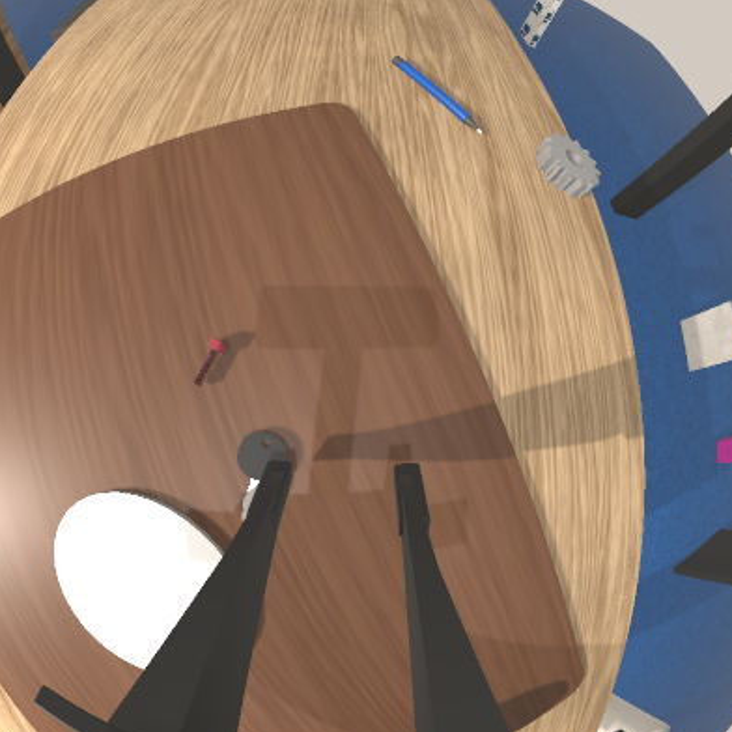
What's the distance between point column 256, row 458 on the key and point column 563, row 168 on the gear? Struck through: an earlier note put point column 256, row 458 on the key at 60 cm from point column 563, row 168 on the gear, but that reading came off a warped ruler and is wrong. roughly 24.2 cm
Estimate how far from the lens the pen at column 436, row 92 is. Its depth is about 18.6 cm.
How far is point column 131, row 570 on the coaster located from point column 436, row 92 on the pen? Straight line: 32.3 cm.
